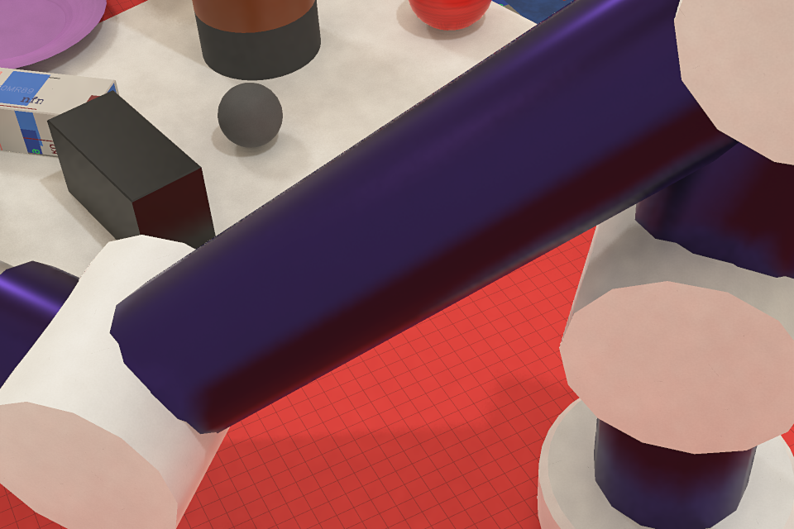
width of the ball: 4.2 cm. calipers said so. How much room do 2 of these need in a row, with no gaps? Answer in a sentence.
That would be 8.4 cm.
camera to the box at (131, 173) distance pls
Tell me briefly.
72 cm.
